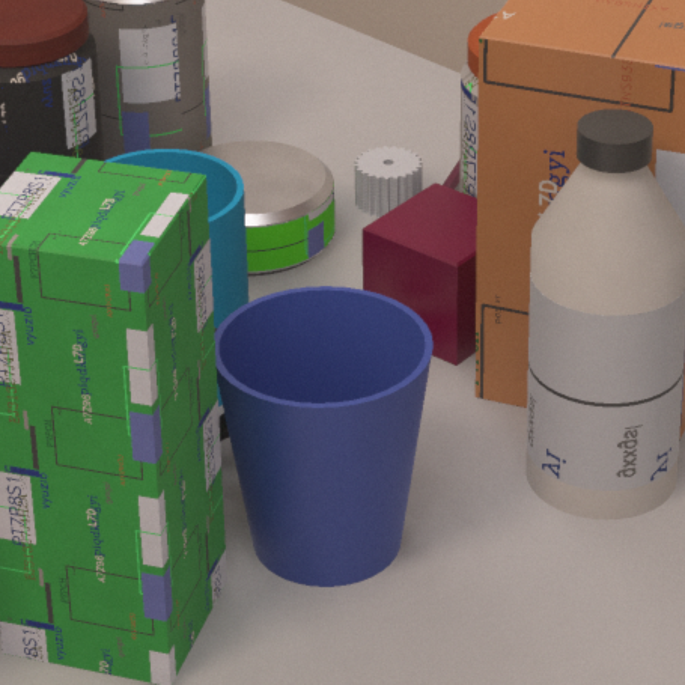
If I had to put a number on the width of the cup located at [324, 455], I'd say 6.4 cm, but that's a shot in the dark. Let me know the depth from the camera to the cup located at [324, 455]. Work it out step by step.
Actual size: about 7.4 cm
Edges: (229, 436), (417, 436)
Size in pixels = 417 - 229 = 188 px
Focal length: about 2380 px
Distance from the camera = focal length * actual size / size in pixels = 2380 * 7.4 / 188 = 93.7 cm
